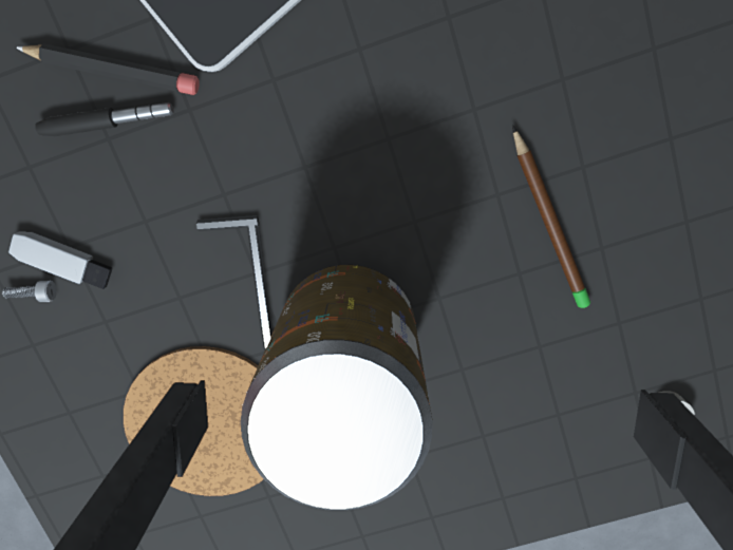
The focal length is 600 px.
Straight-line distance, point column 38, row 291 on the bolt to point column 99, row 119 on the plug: 98 millimeters.
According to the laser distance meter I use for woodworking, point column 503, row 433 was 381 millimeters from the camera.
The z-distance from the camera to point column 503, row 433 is 381 millimeters.
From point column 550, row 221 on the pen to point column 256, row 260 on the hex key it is 169 millimeters.
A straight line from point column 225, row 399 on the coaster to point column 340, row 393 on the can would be 155 millimeters long.
